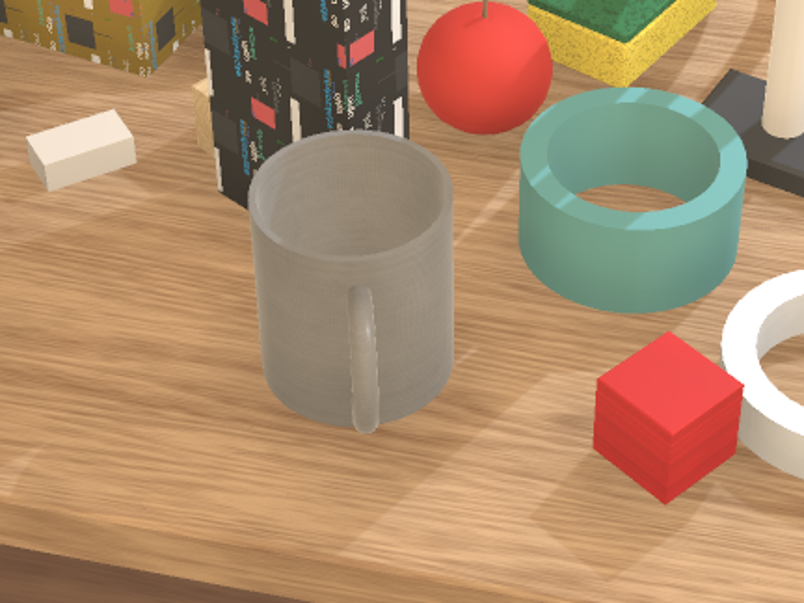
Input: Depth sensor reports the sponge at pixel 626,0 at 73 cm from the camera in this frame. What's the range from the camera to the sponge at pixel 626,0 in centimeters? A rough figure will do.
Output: According to the information above, 73 cm.
